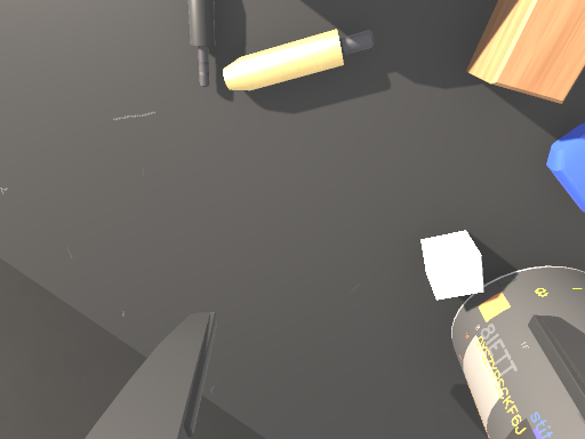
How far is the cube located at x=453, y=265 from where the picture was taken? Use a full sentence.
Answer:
The range from the camera to the cube located at x=453, y=265 is 154 millimetres.
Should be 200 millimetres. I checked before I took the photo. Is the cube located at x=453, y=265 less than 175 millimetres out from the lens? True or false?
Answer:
False.
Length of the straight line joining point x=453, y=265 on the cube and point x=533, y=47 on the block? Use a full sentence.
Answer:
The direct distance between point x=453, y=265 on the cube and point x=533, y=47 on the block works out to 106 millimetres.
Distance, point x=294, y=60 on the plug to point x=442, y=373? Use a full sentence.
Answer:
The direct distance between point x=294, y=60 on the plug and point x=442, y=373 works out to 240 millimetres.
